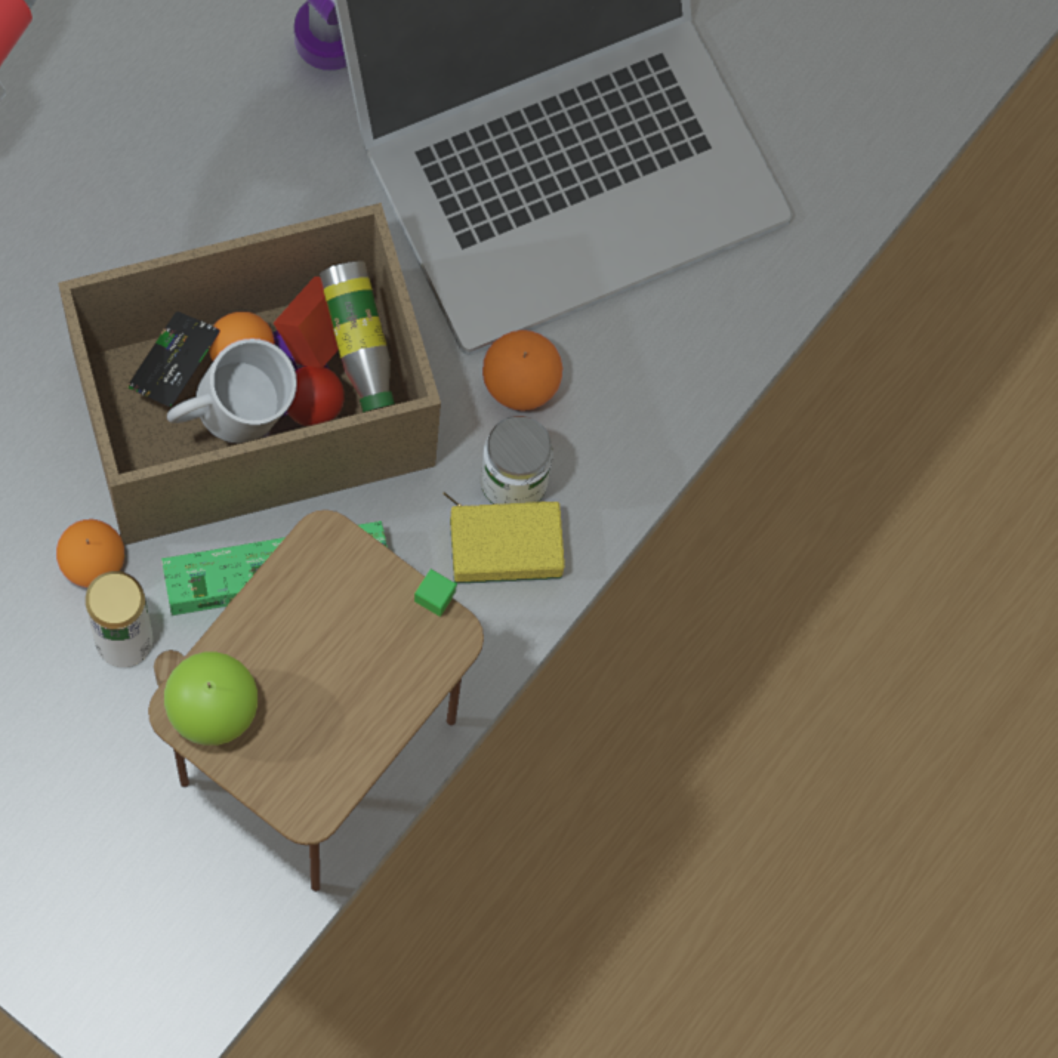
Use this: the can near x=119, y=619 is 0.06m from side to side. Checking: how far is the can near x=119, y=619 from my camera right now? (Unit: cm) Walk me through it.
True span = 6.0 cm (from the question)
Opposite edges: (91, 625), (147, 613)
Span in pixels = sqrt((147 - 91)^2 + (625 - 613)^2) = 57 px
Focal length ≈ 3230 px
Distance = focal length * true span / span in pixels = 3230 * 6.0 / 57 = 340.0 cm
